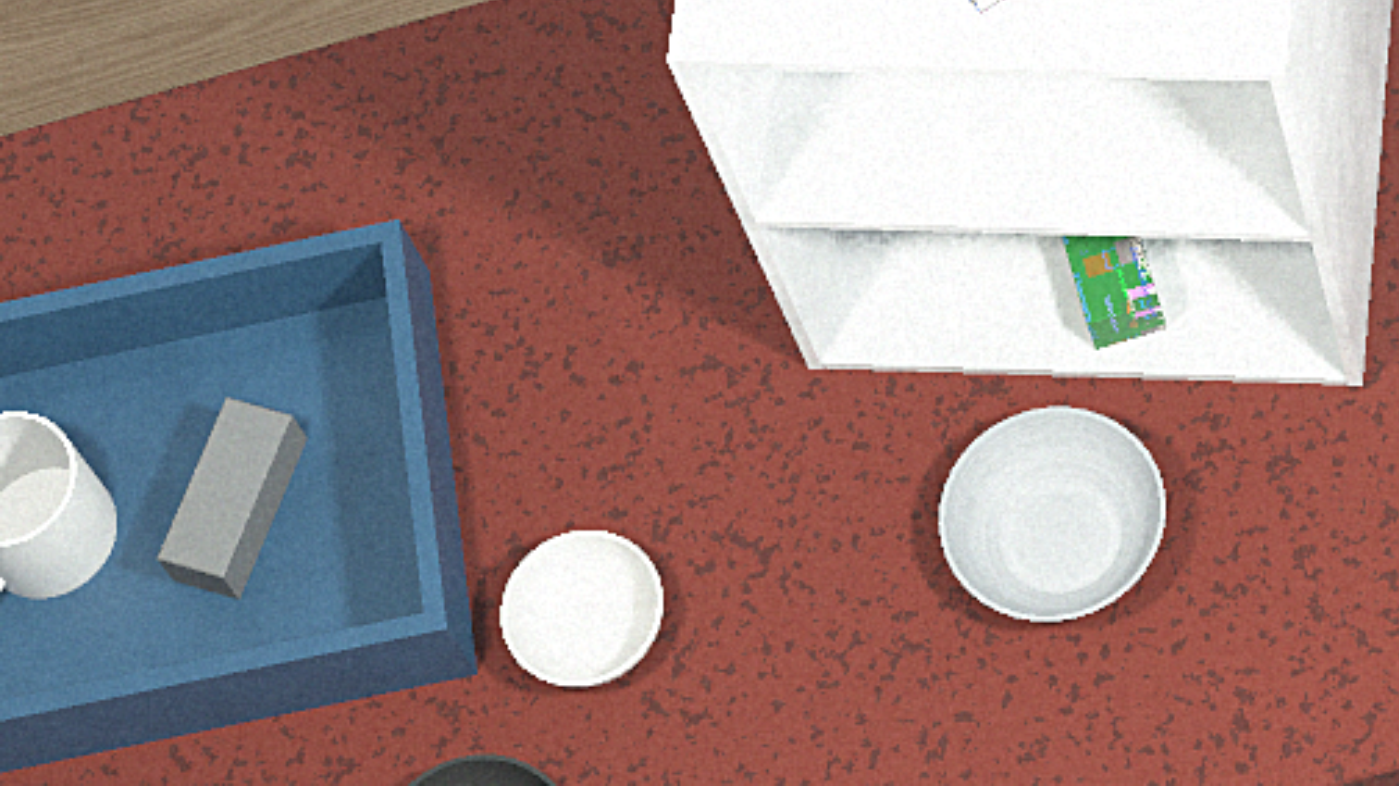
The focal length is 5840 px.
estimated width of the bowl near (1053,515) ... 0.13m
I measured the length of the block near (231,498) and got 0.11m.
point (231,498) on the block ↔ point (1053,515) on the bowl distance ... 0.47m
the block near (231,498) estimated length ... 0.11m
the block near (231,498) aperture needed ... 0.05m
